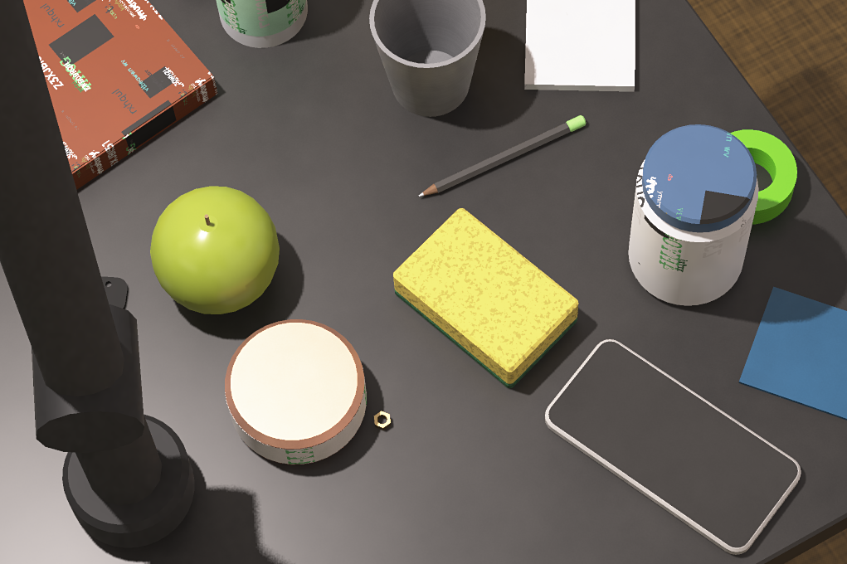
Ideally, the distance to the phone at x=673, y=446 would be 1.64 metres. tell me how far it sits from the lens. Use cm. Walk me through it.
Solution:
Real size ≈ 7.1 cm
Endpoints: (640, 491), (704, 399)
Apparent size = √((704 - 640)² + (491 - 399)²) = 112 px
Focal length ≈ 2290 px
Depth = focal length · real size / apparent size = 2290 · 7.1 / 112 = 145.2 cm
